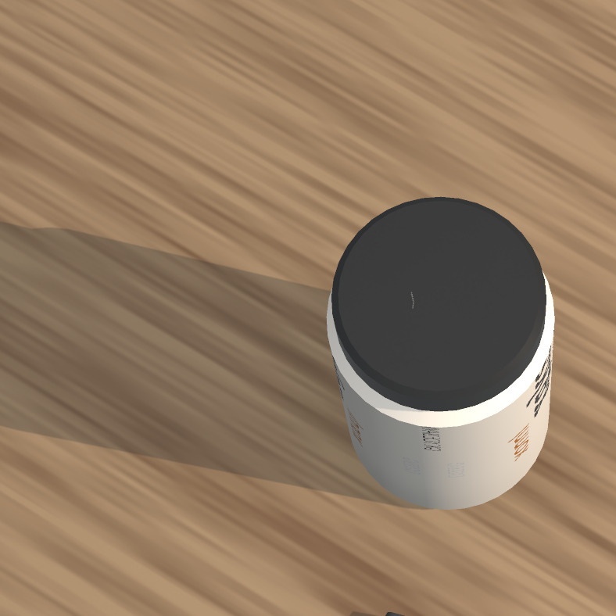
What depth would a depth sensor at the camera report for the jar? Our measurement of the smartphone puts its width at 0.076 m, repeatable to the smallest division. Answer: The z-distance from the camera to the jar is 0.662 m.
